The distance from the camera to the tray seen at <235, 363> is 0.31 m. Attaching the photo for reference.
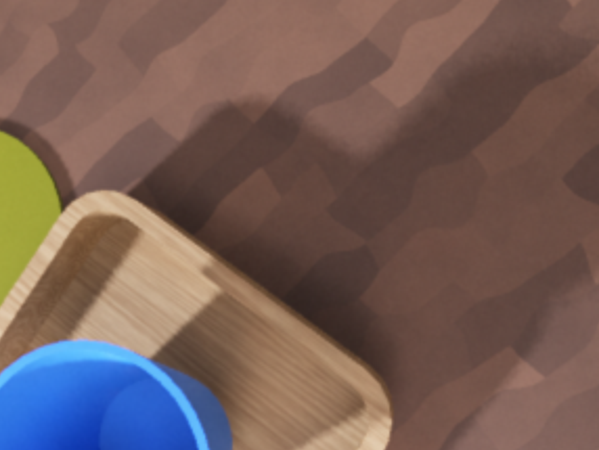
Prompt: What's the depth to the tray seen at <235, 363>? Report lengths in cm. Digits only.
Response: 31

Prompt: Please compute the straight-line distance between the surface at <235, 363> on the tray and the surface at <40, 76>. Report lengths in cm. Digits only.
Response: 15.9

